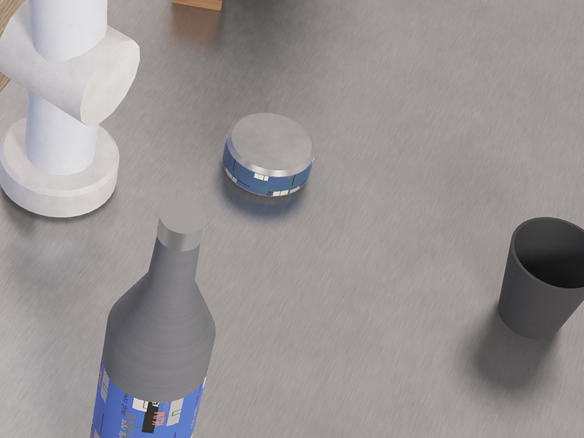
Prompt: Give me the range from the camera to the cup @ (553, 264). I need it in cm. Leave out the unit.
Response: 135

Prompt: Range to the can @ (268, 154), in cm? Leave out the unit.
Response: 138.3

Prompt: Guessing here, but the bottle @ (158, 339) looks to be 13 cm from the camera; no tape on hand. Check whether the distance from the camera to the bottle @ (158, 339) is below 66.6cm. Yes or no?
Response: No.

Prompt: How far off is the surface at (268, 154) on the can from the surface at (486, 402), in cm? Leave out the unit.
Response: 30.7

